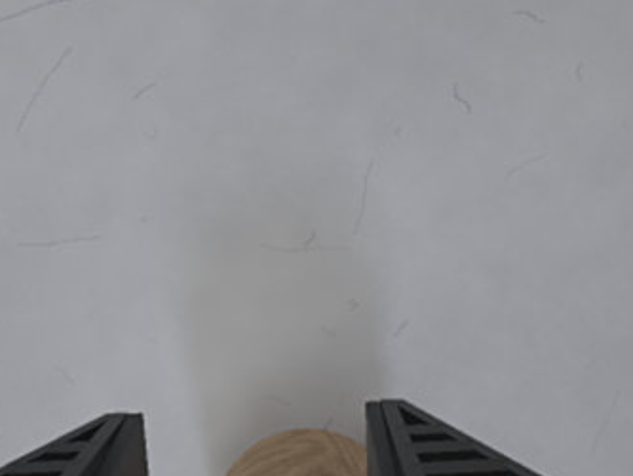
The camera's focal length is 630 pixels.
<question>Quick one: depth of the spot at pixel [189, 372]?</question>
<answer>about 18 cm</answer>
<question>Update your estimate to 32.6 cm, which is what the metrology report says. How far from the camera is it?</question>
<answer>32.6 cm</answer>
